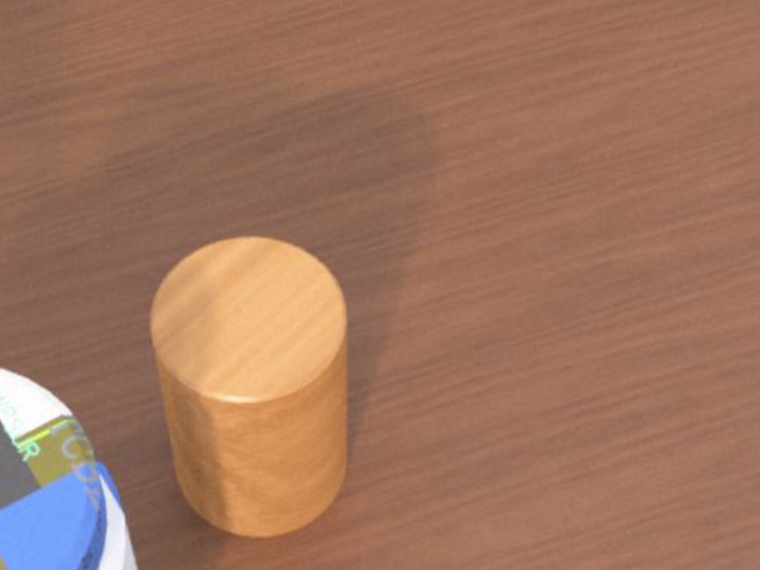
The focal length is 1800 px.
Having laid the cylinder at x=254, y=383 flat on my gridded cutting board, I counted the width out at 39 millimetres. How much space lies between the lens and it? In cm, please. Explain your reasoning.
True span ≈ 3.9 cm (given)
Edge pixels: (162, 388), (346, 384)
Span in the image = √((346 − 162)² + (388 − 384)²) = 184 px
Depth = focal length × true span / span in the image = 1800 × 3.9 / 184 = 38.2 cm
